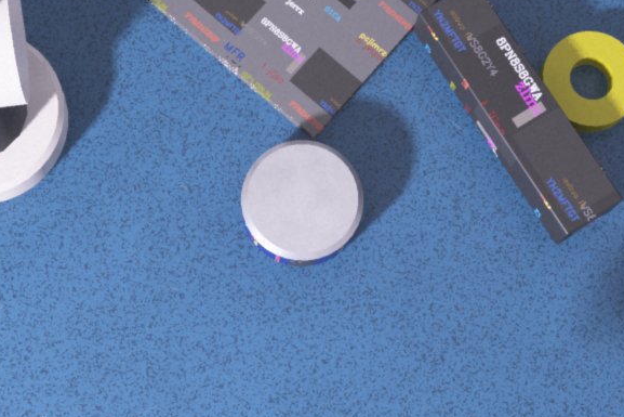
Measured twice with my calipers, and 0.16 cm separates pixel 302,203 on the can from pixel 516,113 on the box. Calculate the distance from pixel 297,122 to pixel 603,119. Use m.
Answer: Approximately 0.219 meters
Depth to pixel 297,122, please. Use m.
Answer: Approximately 1.202 meters
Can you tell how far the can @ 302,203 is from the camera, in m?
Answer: Approximately 1.165 meters
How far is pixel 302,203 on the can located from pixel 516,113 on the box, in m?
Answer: Roughly 0.163 meters. The 0.16 cm figure must have the wrong number or unit.
